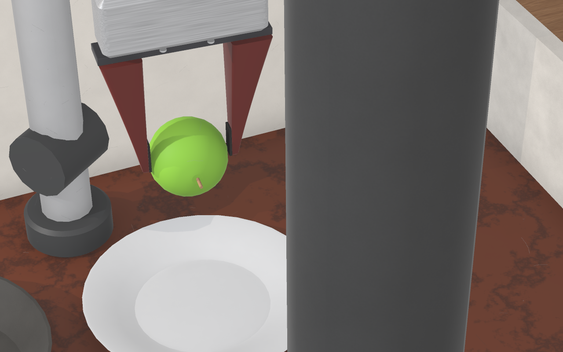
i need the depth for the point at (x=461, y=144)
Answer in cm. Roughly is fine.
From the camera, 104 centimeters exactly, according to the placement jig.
104 centimeters
